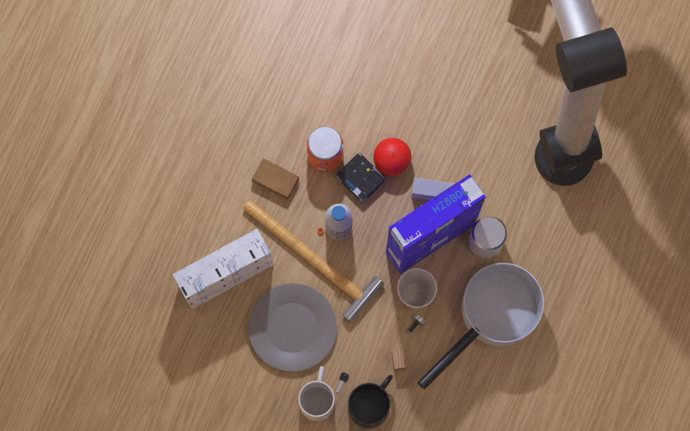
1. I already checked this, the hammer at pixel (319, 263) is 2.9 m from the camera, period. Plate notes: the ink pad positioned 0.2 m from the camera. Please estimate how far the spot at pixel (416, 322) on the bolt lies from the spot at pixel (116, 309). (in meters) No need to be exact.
0.5 m
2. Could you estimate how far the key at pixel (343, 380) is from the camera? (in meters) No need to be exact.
2.9 m
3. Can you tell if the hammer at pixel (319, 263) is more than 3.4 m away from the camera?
nope
